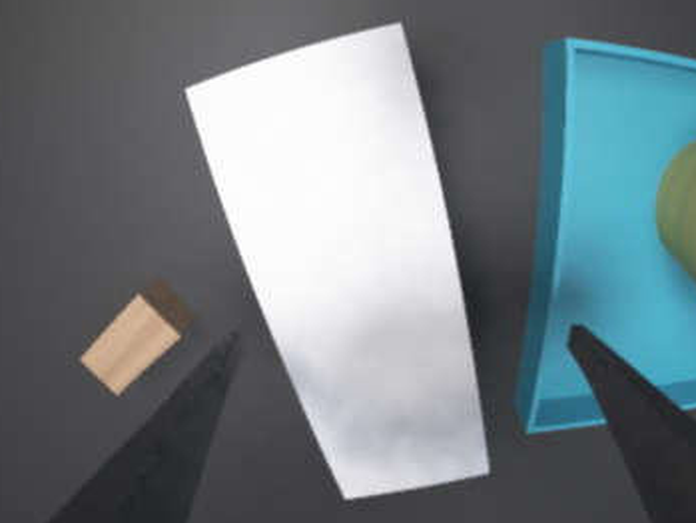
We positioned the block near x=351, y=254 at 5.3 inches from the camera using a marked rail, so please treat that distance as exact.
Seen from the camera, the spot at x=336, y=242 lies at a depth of 5.3 inches.
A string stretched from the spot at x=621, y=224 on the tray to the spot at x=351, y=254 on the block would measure 4.8 inches.
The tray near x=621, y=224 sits 6.7 inches from the camera.
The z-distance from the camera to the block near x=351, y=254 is 5.3 inches.
